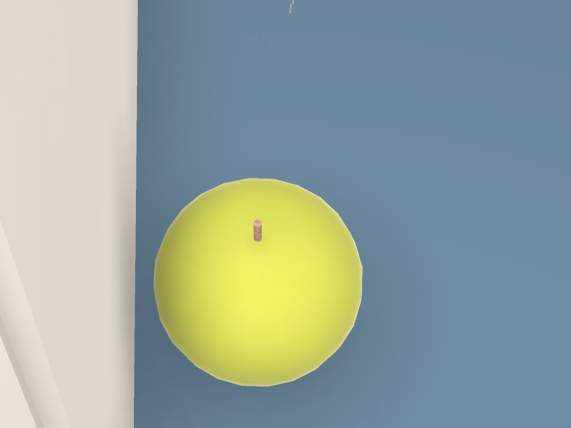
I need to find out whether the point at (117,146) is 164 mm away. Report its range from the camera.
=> 467 mm
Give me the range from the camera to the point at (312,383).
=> 508 mm
